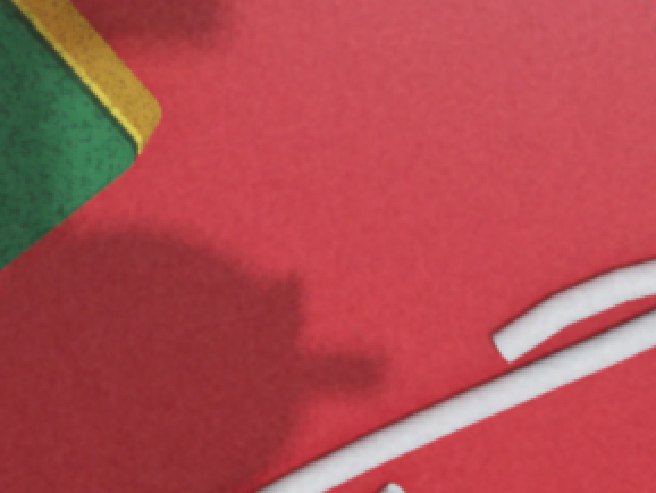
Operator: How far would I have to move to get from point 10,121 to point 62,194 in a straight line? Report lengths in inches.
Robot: 0.6 inches
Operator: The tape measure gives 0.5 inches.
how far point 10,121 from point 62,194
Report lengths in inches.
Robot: 0.5 inches
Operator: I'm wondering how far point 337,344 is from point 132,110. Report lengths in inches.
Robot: 2.2 inches
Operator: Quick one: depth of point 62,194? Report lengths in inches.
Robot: 7.5 inches
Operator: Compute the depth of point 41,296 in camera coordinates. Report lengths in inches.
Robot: 8.8 inches
